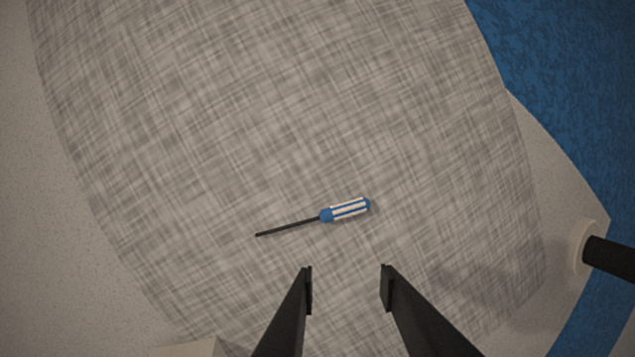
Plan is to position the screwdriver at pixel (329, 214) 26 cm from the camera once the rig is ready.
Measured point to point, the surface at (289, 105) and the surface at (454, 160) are 15.7 cm apart.
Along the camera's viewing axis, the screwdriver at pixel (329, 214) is 21.9 cm out.
